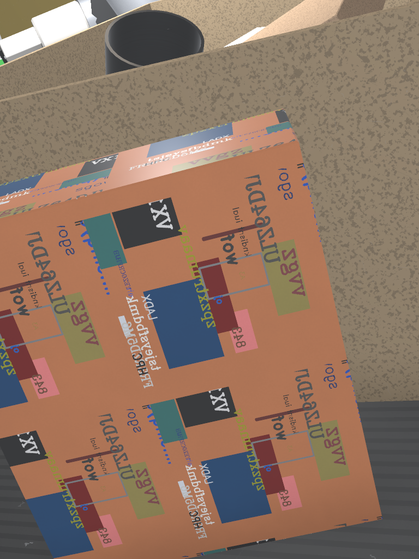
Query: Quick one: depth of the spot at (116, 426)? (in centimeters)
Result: around 33.6 cm
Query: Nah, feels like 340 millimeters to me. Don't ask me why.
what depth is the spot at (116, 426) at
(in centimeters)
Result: around 33.6 cm
